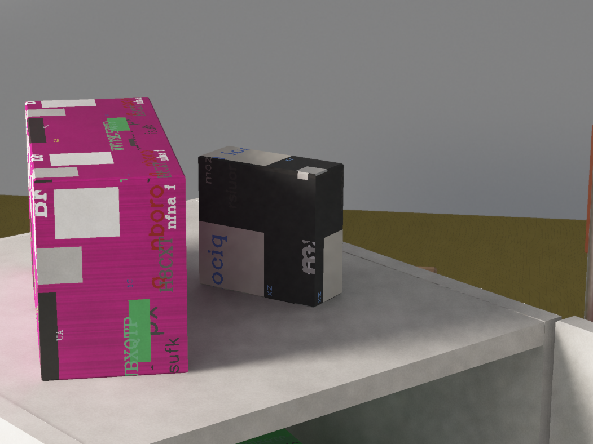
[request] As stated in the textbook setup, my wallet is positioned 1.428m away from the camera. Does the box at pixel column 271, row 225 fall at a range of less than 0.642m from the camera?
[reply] No
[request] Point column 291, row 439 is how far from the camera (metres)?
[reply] Estimated at 0.936m.
